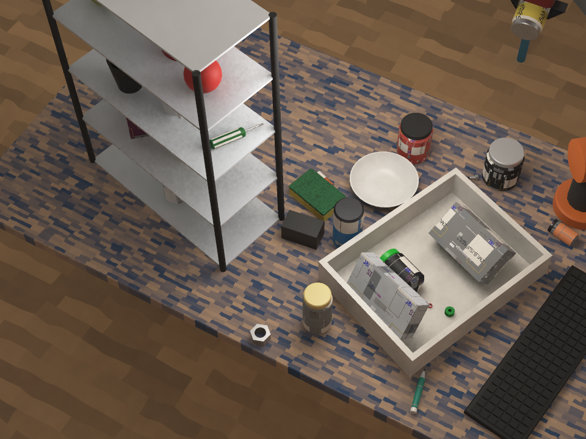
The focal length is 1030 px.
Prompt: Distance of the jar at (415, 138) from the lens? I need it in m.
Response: In camera coordinates, the jar at (415, 138) has a depth of 2.34 meters.

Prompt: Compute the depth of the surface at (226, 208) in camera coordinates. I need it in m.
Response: In camera coordinates, the surface at (226, 208) has a depth of 2.16 meters.

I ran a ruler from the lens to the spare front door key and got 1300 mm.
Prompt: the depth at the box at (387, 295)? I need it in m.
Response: The box at (387, 295) has a depth from the camera of 2.11 meters.

